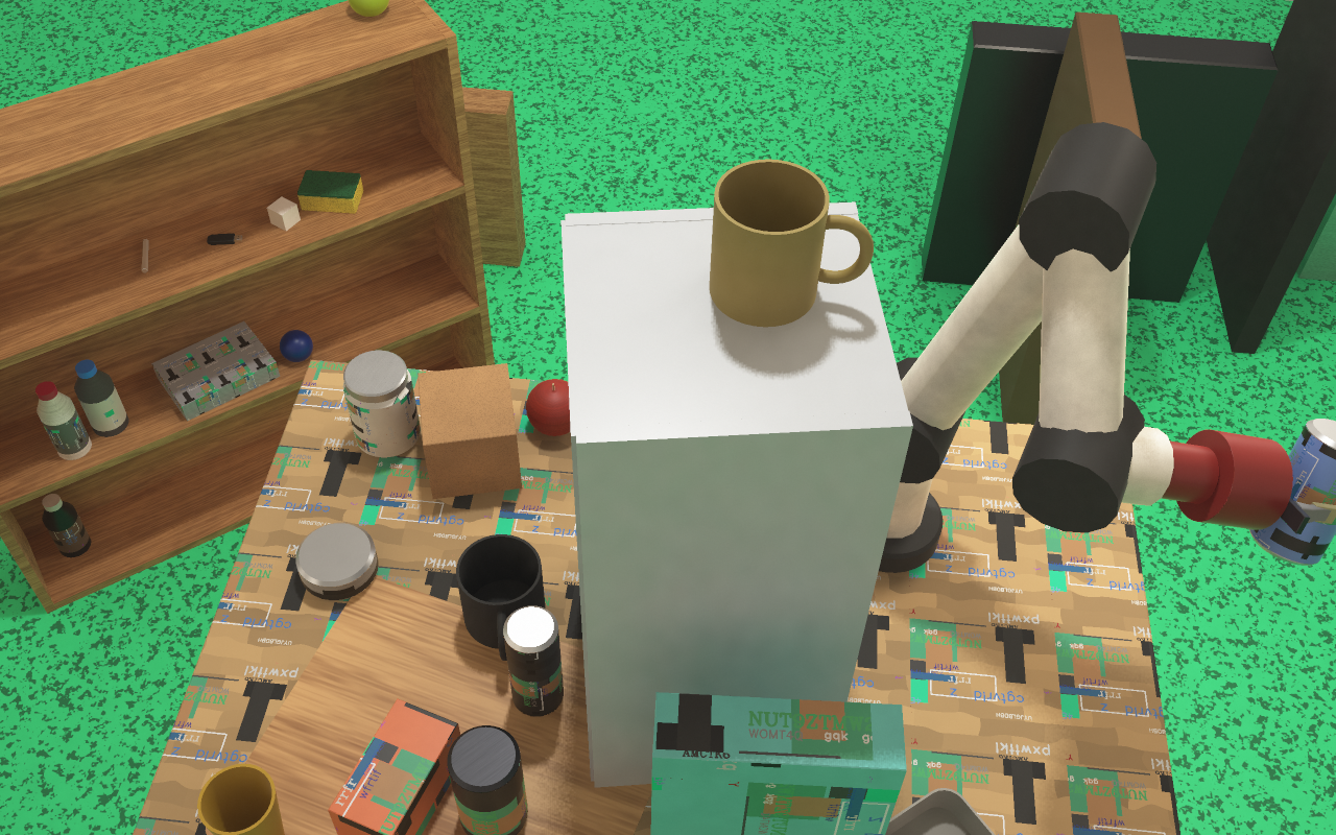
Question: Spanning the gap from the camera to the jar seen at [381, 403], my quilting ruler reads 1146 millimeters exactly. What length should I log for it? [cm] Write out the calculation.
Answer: Distance from the camera: about 114.6 cm (from the question)
Endpoints: (369, 351), (394, 455)
Size in pixels = sqrt((394 - 369)^2 + (455 - 351)^2) = 107 px
Focal length: about 1360 px
Real size = distance from the camera * size in pixels / focal length = 114.6 * 107 / 1360 = 9.0 cm
